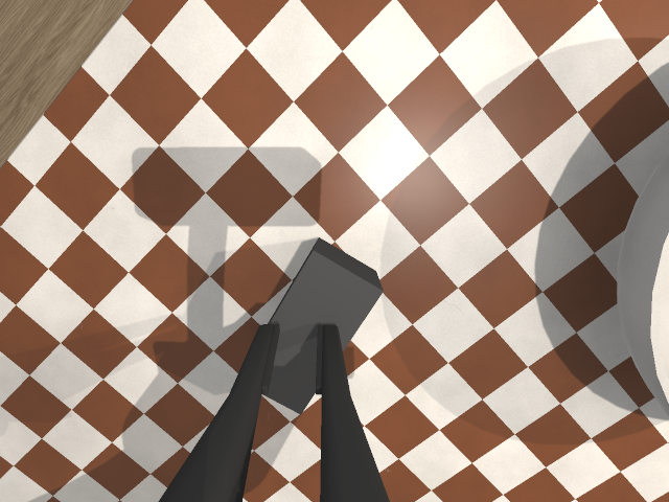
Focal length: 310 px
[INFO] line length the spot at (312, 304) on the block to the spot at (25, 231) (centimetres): 15.9
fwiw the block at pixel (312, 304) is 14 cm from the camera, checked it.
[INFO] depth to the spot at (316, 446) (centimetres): 19.4
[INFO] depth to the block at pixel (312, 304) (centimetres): 14
